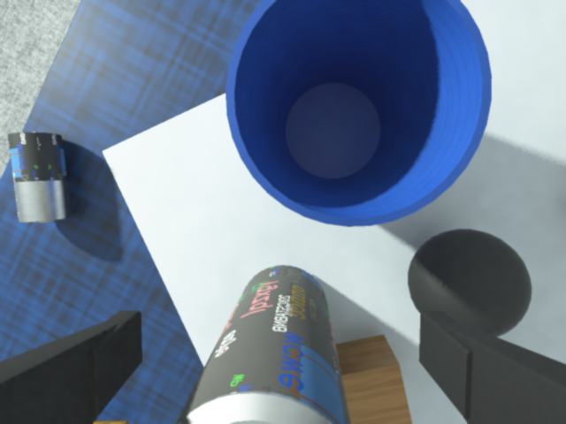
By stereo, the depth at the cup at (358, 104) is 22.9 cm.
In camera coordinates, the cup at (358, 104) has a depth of 22.9 cm.
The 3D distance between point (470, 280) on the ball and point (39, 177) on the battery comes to 26.5 cm.
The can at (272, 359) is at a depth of 11.7 cm.
